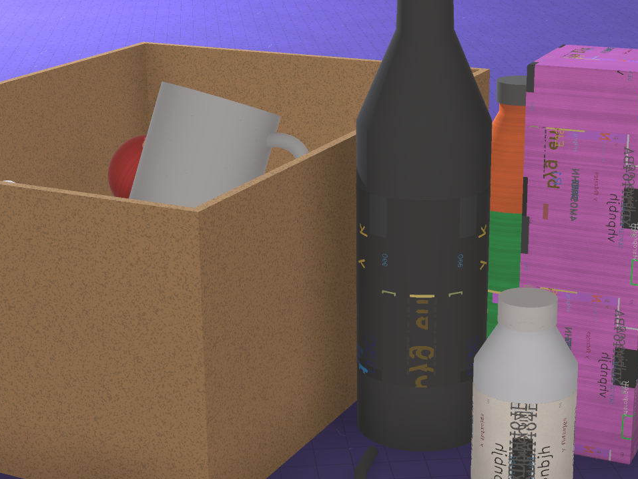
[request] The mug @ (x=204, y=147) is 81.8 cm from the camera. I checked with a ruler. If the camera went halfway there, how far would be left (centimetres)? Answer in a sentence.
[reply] Going by the figure you gave, it's 40.9 cm.
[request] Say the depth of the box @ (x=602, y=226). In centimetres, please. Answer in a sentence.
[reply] The z-distance from the camera to the box @ (x=602, y=226) is 68.7 cm.
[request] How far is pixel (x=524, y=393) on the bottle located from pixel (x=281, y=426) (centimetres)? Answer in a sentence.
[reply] Between pixel (x=524, y=393) on the bottle and pixel (x=281, y=426), the distance is 13.9 cm.
